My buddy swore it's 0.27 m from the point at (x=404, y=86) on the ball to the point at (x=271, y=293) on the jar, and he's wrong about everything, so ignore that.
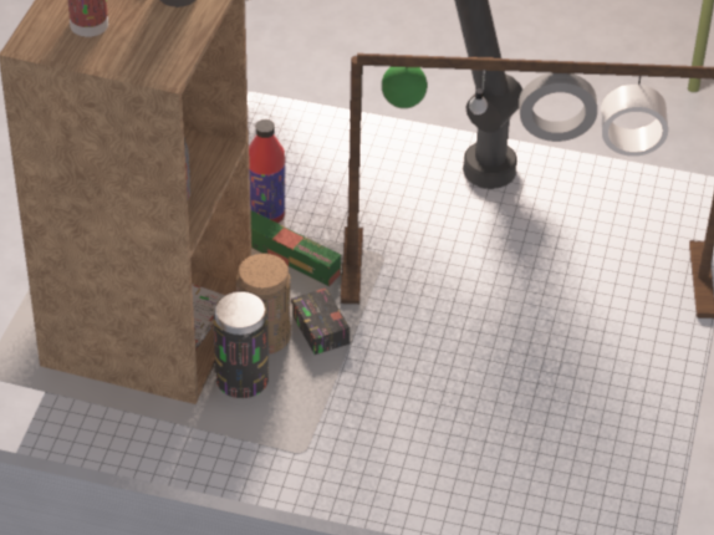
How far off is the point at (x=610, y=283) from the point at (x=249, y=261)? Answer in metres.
Around 0.58 m.
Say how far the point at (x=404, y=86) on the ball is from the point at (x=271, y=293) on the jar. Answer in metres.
roughly 0.36 m
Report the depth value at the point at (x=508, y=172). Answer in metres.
The depth is 3.38 m.
